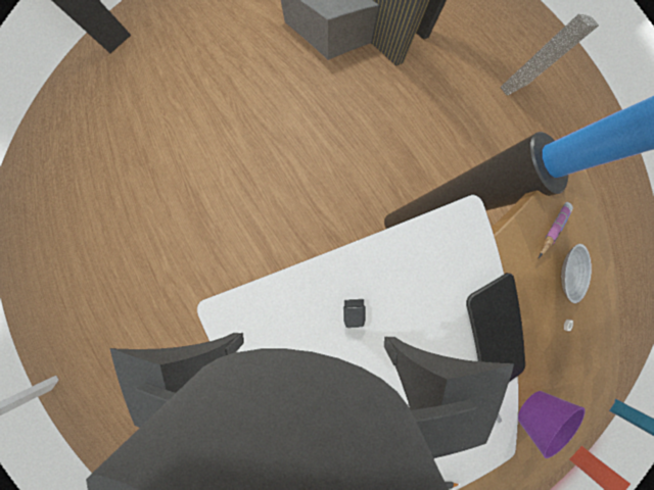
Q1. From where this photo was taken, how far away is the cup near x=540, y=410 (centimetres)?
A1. about 19.4 cm

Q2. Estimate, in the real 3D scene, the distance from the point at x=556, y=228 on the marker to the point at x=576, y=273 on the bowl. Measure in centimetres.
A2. about 10.1 cm

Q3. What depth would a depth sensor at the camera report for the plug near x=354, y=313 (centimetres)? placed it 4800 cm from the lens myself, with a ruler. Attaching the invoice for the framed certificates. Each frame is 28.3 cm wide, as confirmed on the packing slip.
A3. It looks closer to 22.4 cm, so I'd double-check that 4800 cm.

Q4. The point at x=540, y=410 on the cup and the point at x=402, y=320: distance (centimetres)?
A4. about 28.1 cm

